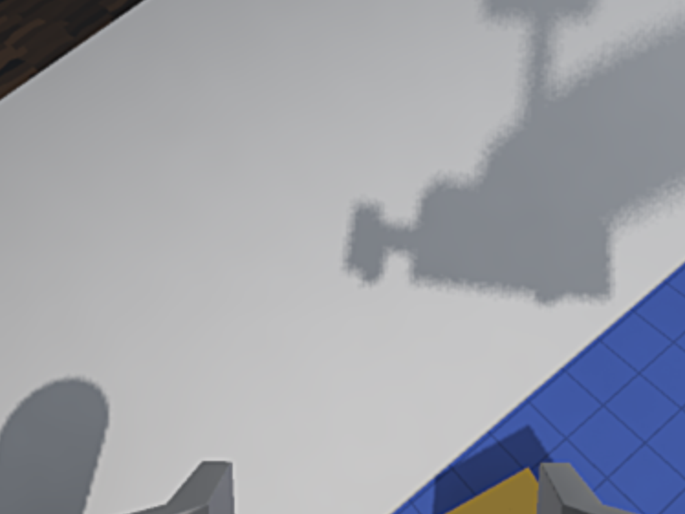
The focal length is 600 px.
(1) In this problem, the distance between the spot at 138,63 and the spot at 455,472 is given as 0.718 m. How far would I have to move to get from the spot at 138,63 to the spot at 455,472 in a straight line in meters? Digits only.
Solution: 0.718
